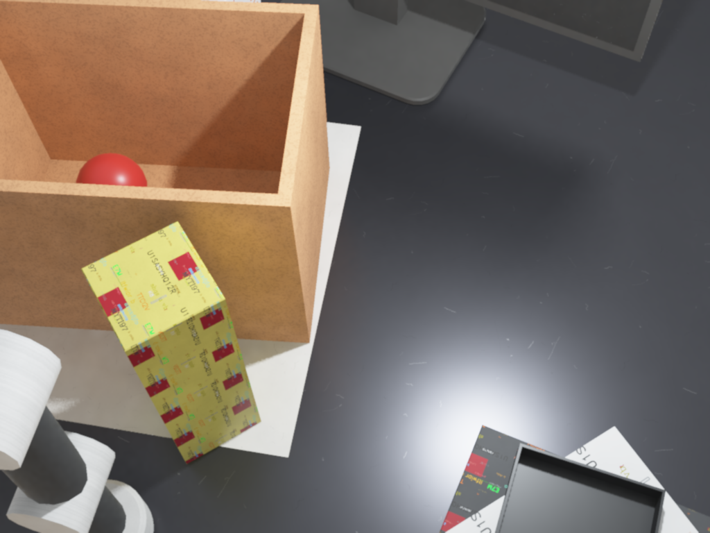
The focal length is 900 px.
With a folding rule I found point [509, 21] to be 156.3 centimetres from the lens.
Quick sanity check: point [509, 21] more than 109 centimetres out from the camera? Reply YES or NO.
YES
